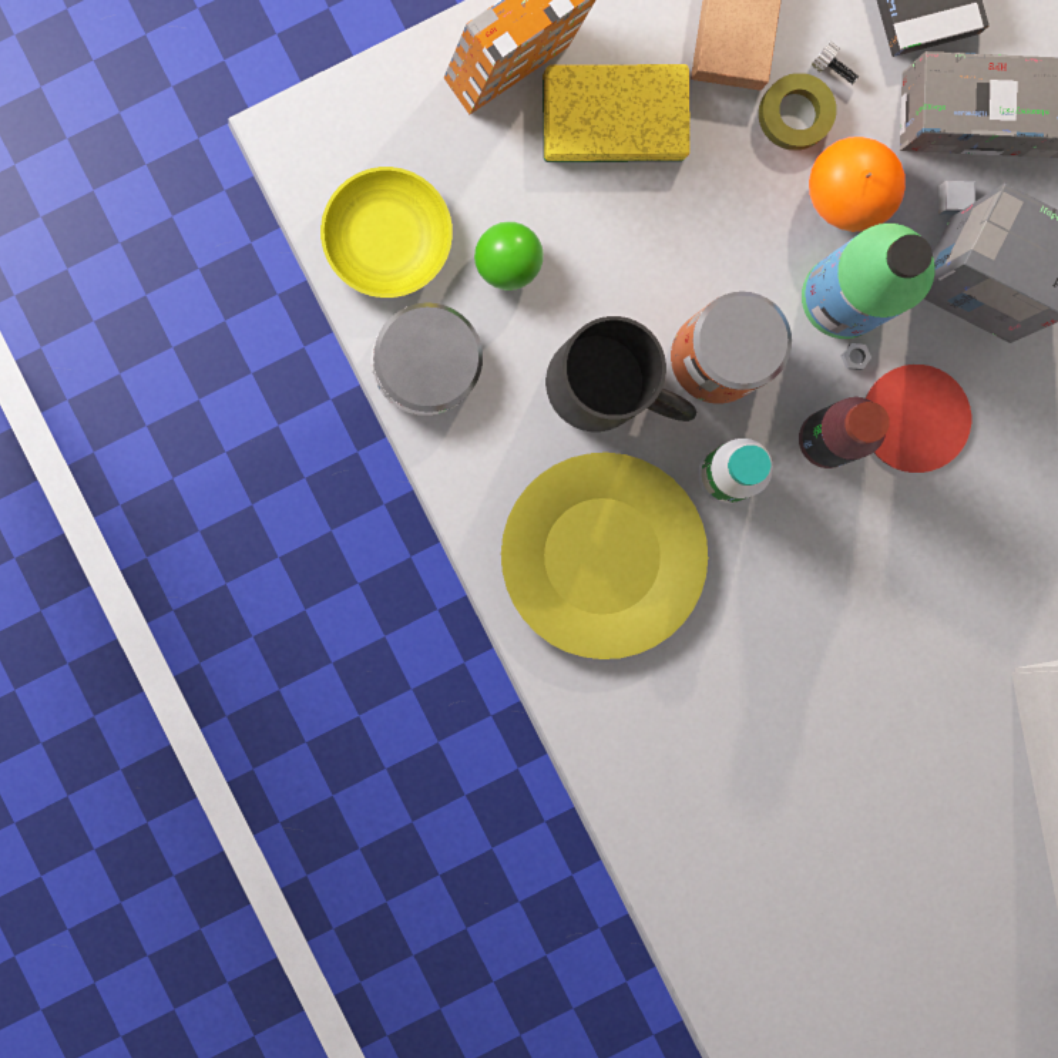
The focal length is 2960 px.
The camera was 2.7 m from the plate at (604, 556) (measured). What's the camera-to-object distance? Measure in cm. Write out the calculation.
Depth = 270.0 cm (from the question)
No estimate is needed, so the answer is 270.0 cm.
